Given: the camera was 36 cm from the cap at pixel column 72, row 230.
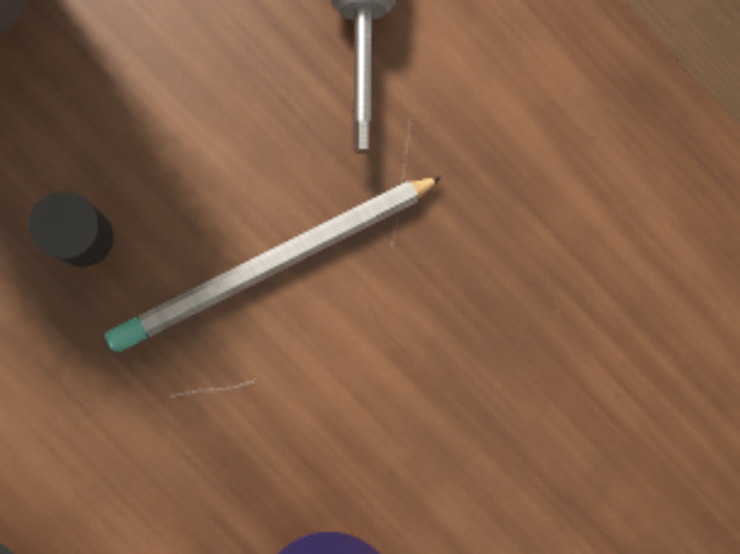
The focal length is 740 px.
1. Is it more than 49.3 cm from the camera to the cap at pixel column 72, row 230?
no
